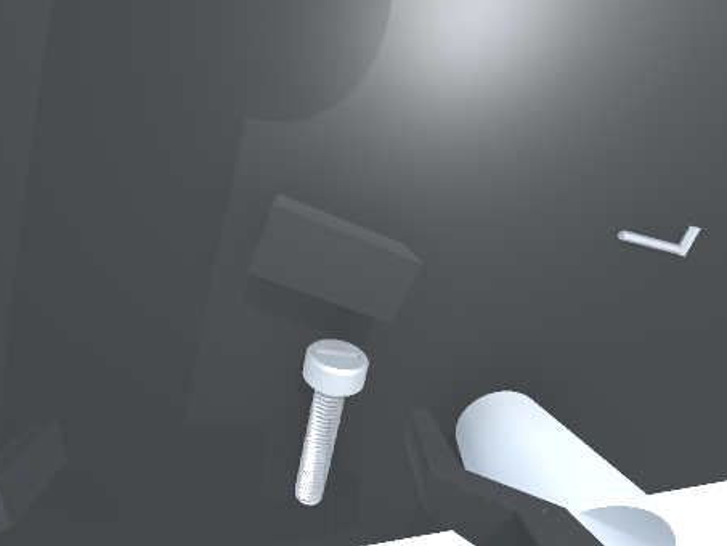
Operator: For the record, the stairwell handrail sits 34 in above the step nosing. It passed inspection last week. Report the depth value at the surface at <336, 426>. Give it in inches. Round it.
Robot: 8 in
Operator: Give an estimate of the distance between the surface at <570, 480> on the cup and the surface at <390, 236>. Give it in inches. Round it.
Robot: 5 in
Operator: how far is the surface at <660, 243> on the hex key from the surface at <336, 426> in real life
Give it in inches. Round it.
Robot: 7 in
